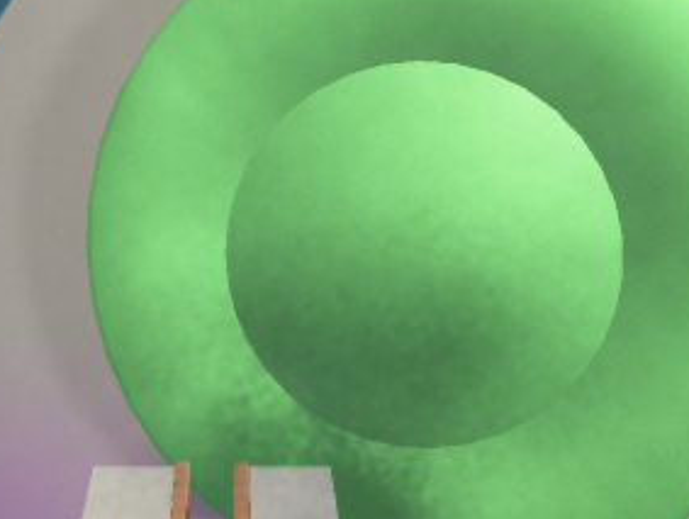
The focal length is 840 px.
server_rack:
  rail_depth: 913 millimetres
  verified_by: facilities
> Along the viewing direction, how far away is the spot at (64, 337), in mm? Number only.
332
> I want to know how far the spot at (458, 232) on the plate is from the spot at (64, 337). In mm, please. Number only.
164
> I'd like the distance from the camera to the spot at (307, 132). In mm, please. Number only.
294
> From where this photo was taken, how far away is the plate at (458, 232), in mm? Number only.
289
